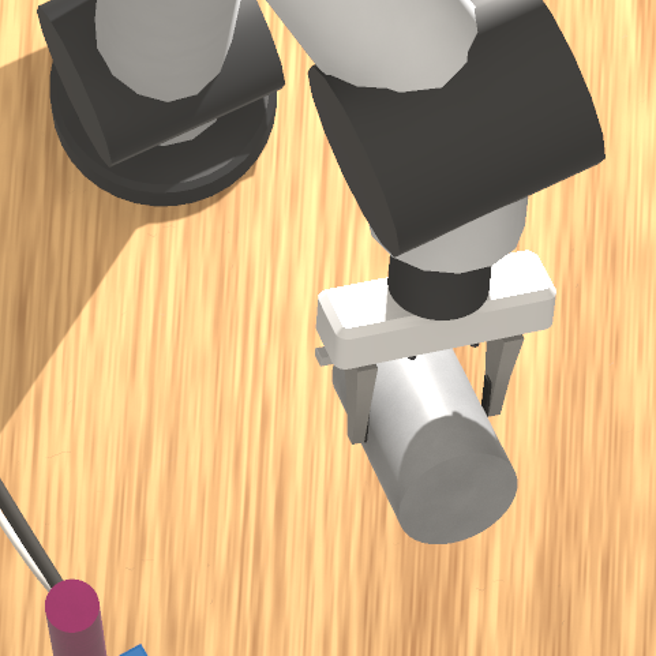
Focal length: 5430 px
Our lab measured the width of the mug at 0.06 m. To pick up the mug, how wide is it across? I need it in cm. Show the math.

Actual size = 6.0 cm (given)
Answer: 6.0 cm
